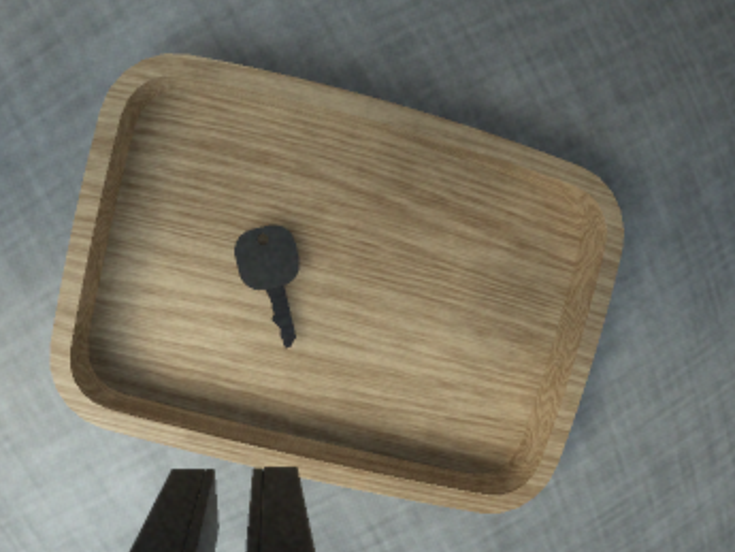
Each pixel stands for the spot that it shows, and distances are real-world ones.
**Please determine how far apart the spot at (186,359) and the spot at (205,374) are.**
About 9 millimeters, straight-line.

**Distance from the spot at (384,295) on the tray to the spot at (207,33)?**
Approximately 116 millimeters.

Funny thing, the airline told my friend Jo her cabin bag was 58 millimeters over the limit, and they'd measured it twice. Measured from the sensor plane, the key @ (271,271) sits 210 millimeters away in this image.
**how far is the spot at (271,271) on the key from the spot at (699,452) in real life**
216 millimeters

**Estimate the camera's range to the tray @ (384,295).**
It's 221 millimeters away.

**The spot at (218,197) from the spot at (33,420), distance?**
I get 115 millimeters.

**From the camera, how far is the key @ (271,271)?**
It's 210 millimeters away.

